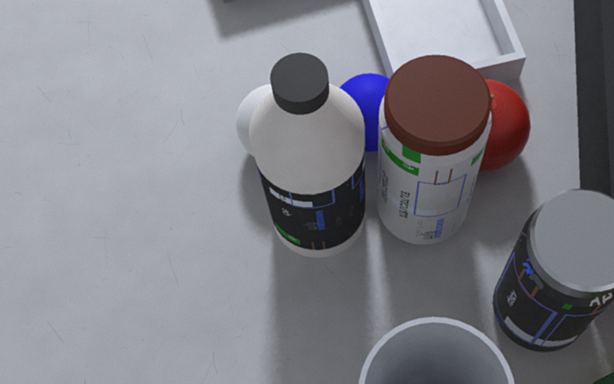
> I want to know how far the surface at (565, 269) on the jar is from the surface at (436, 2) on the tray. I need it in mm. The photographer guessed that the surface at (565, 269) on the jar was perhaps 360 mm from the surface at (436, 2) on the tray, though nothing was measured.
My estimate is 306 mm.
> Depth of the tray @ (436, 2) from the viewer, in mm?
The camera is 636 mm from the tray @ (436, 2).
